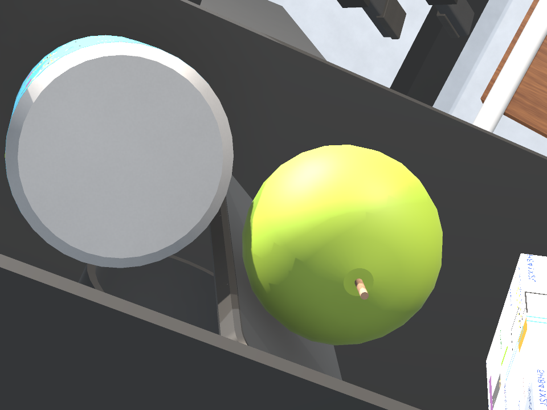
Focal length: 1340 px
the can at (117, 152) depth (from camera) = 43 centimeters
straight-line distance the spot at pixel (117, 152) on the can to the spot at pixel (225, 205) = 7 centimeters
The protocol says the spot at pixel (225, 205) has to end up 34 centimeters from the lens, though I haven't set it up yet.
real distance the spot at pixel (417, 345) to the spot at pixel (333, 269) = 21 centimeters
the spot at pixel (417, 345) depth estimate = 61 centimeters
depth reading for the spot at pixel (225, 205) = 49 centimeters
